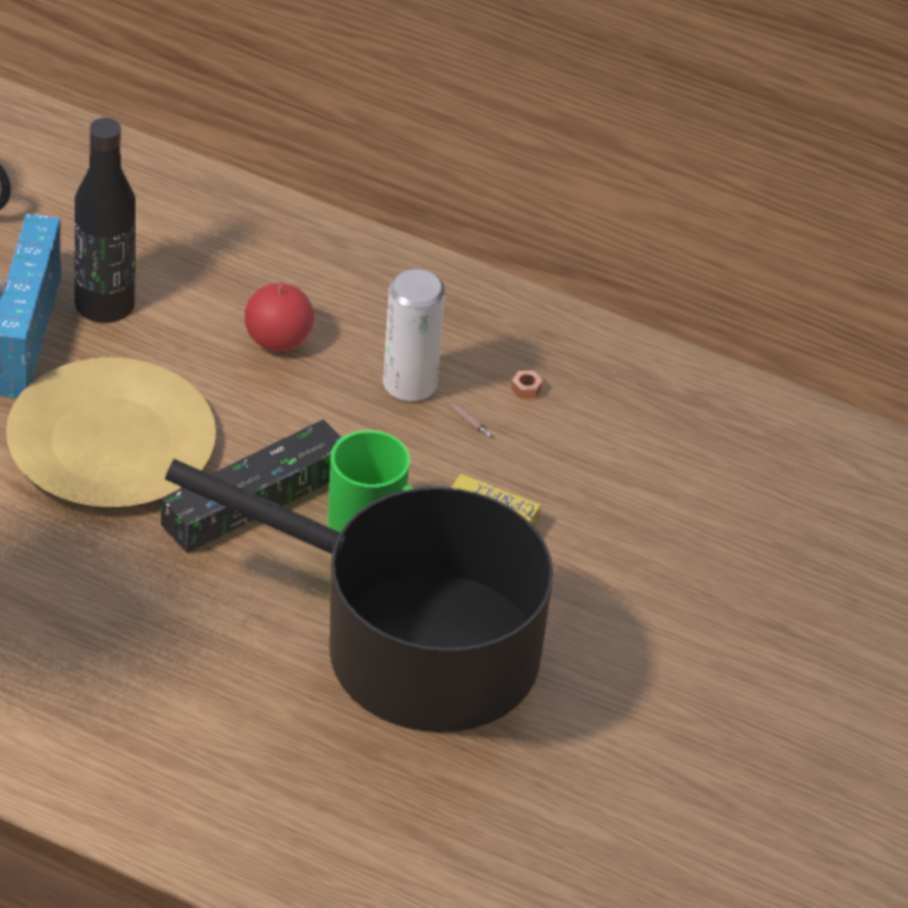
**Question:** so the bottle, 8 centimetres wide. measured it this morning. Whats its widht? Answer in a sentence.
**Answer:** The true width of the bottle is 8 centimetres.

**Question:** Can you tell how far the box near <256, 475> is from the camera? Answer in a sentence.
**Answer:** Seen from the camera, the box near <256, 475> lies at a depth of 550 centimetres.

